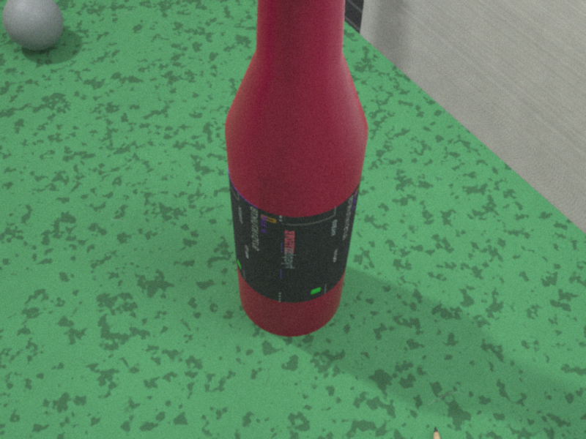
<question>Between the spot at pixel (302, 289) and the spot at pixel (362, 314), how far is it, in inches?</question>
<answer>From the spot at pixel (362, 314) to the spot at pixel (302, 289) it is 2.6 inches.</answer>
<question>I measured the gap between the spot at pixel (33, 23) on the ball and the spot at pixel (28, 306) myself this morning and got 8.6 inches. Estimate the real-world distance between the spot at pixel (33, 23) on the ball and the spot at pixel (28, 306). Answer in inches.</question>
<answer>The Euclidean distance from the spot at pixel (33, 23) on the ball to the spot at pixel (28, 306) measures 8.6 inches.</answer>
